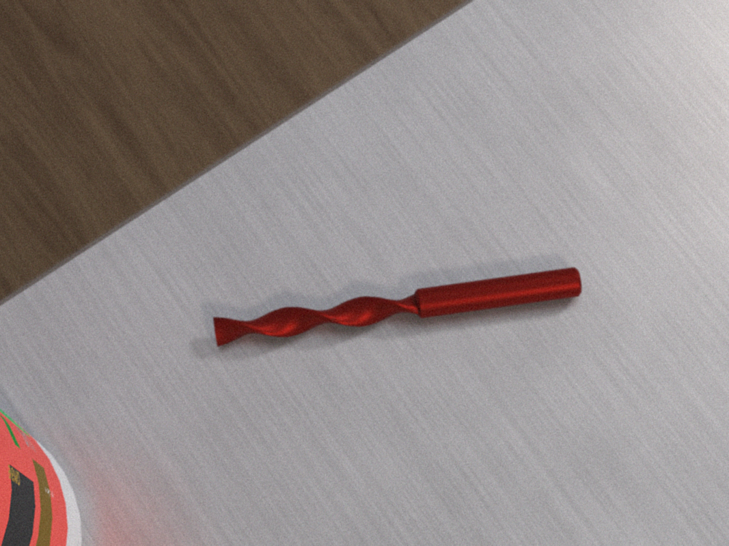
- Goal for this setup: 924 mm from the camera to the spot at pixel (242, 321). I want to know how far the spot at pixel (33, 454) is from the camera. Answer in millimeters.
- about 301 mm
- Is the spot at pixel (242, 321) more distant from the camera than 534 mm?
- no
